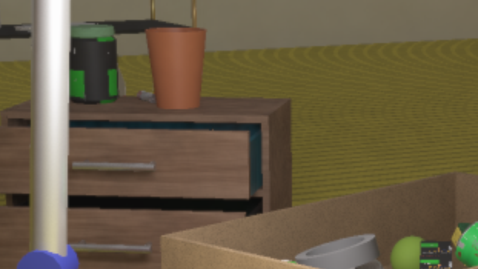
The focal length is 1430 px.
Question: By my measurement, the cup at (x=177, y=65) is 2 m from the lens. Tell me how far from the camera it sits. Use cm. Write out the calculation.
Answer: Distance ≈ 200.0 cm (your figure)
So the depth is 200.0 cm.
